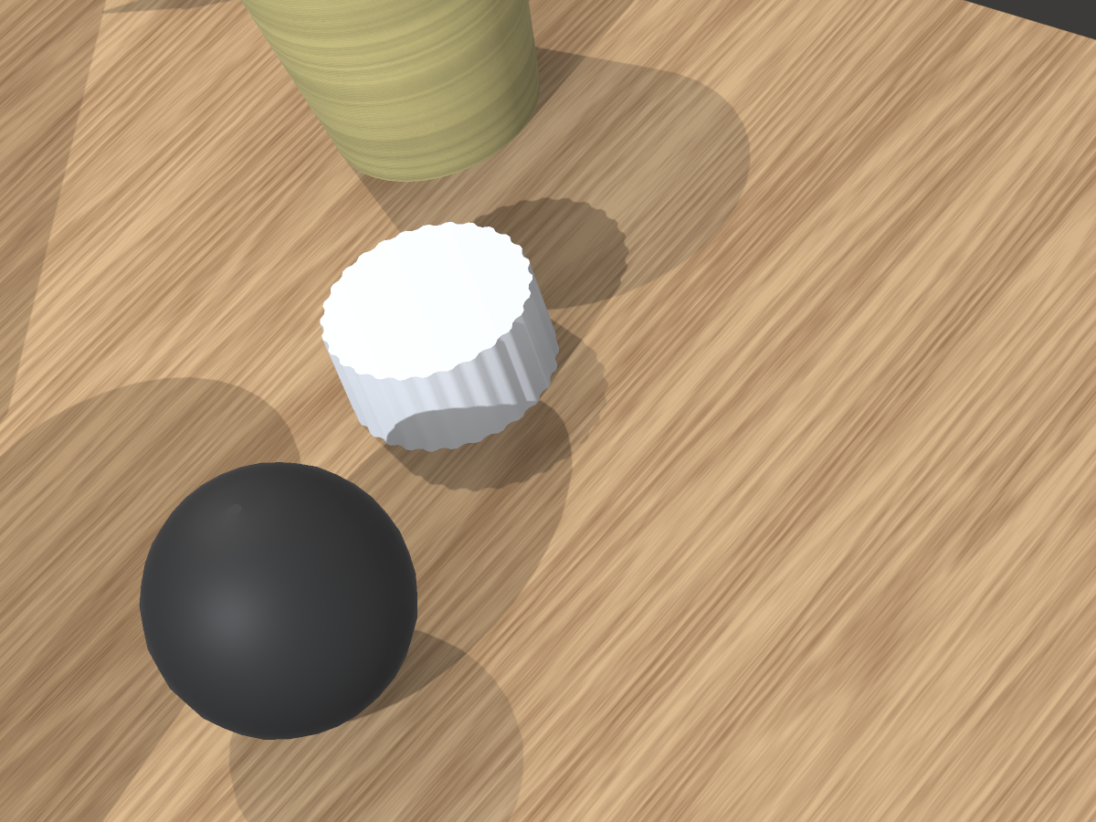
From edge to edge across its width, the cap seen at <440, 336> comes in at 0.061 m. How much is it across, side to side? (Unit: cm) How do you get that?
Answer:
True size ≈ 6.1 cm (as stated)
There's nothing to calculate: the width is 6.1 cm.
